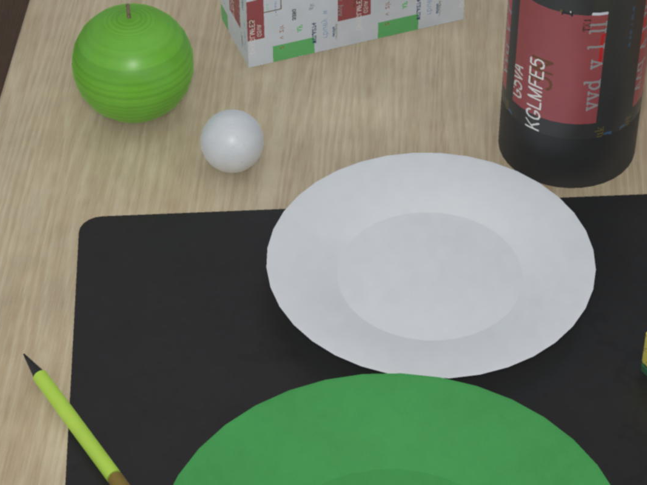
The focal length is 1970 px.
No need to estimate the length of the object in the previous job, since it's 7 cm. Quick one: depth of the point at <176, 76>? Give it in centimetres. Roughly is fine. About 125 cm from the camera.
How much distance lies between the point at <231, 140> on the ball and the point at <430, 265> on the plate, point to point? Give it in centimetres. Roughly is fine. Around 15 cm, point to point.
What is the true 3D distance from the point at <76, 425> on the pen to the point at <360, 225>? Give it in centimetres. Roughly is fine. The distance is about 23 cm.
